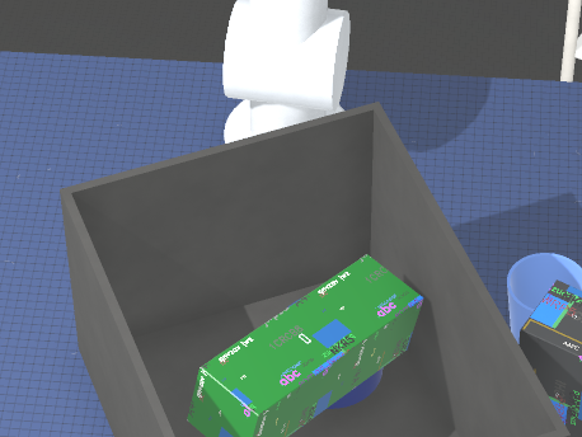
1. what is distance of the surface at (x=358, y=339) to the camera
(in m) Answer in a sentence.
I'd say 2 m.
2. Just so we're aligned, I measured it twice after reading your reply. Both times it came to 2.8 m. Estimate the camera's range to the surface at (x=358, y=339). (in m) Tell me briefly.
2.8 m.
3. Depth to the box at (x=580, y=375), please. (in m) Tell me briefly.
Depth: 2.7 m.
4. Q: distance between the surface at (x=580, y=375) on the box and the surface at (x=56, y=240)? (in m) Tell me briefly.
Straight line: 0.8 m.
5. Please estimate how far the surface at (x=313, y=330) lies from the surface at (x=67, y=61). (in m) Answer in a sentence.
It comes to 0.8 m.
